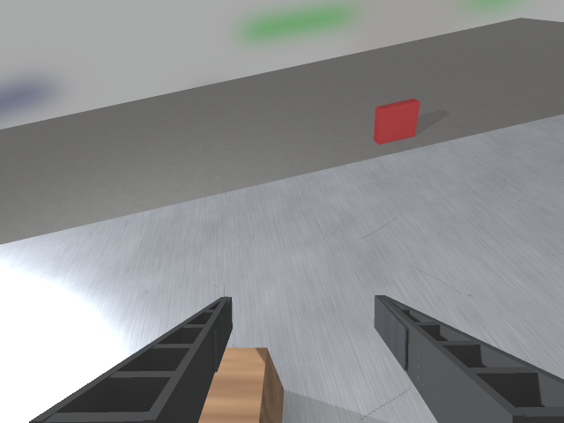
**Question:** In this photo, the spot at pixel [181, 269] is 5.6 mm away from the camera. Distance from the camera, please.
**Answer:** 5.6 mm can't be right. It looks like about 279 mm.

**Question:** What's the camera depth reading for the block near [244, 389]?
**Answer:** Approx. 134 mm

